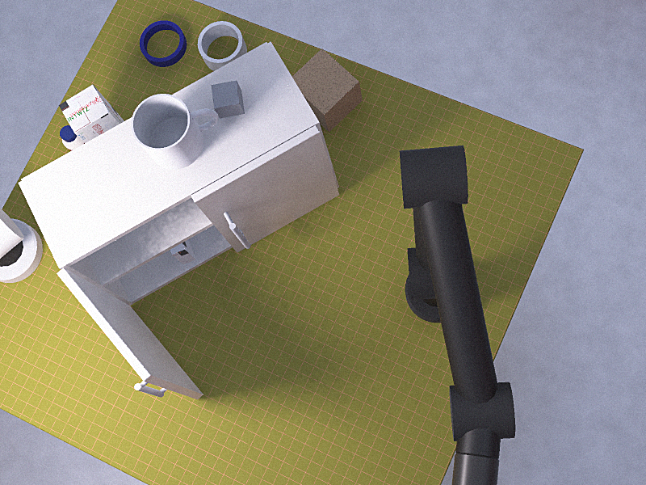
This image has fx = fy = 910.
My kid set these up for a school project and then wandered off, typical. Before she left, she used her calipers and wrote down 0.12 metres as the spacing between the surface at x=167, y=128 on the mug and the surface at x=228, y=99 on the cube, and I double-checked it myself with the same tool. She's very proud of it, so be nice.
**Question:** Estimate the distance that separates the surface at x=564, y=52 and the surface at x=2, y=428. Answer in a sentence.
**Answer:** A straight line from the surface at x=564, y=52 to the surface at x=2, y=428 would be 2.06 metres long.

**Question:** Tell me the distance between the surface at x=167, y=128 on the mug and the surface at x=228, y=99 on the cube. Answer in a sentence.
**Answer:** Between the surface at x=167, y=128 on the mug and the surface at x=228, y=99 on the cube, the distance is 0.12 metres.

